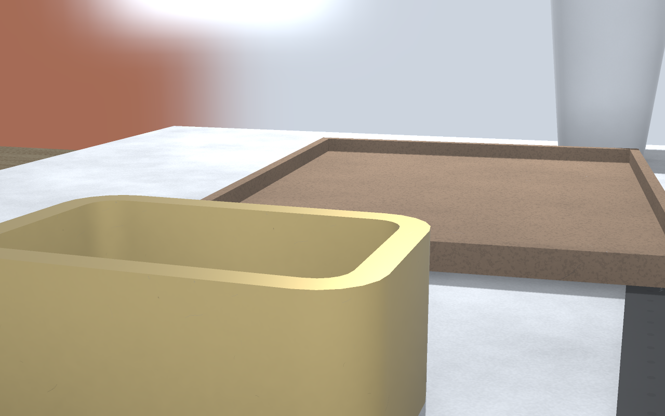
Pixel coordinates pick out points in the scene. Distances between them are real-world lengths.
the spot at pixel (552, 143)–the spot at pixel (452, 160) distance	13.9 centimetres
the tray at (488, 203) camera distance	40.6 centimetres
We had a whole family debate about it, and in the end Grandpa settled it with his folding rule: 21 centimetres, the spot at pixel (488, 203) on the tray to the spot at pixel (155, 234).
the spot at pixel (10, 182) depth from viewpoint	47.4 centimetres
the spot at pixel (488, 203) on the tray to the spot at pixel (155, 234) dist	21 centimetres
